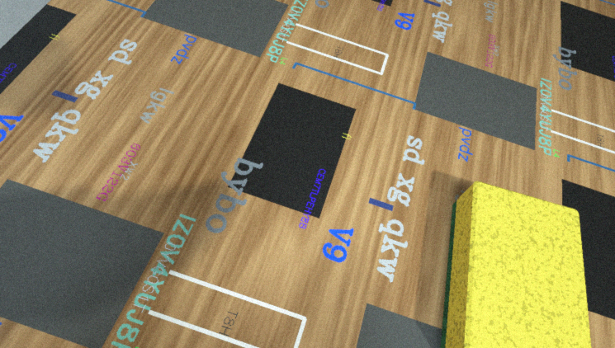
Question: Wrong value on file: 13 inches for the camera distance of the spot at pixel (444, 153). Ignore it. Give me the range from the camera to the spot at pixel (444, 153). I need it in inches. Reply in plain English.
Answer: 12.1 inches.

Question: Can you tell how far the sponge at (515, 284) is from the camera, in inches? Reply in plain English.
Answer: Maybe 8.9 inches.

